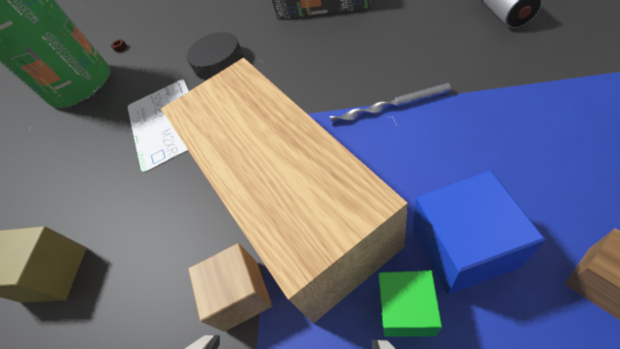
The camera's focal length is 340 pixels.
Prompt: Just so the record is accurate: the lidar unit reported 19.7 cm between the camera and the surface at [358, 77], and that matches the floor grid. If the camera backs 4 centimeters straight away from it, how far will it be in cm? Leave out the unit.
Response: 23.7

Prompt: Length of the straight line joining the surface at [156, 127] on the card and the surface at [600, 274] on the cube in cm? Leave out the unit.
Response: 21.8

